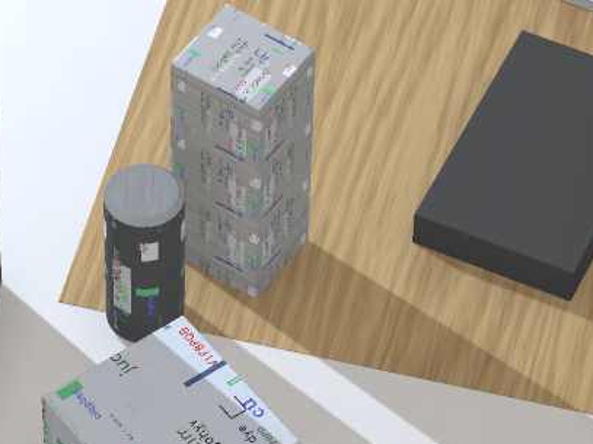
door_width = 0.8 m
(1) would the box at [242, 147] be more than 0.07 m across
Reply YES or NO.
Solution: YES
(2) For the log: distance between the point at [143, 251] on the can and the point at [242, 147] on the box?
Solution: The 3D distance between the point at [143, 251] on the can and the point at [242, 147] on the box comes to 0.09 m.
